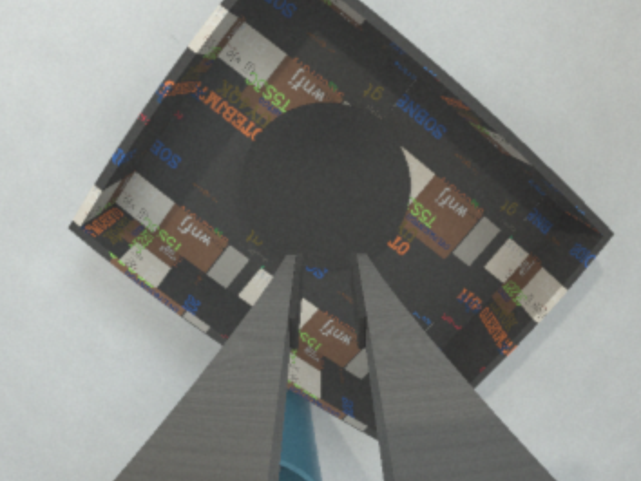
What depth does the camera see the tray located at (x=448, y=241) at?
About 27.1 cm
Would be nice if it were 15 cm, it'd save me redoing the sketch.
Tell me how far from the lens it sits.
About 27.1 cm
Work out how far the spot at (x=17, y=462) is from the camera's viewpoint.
About 34.4 cm
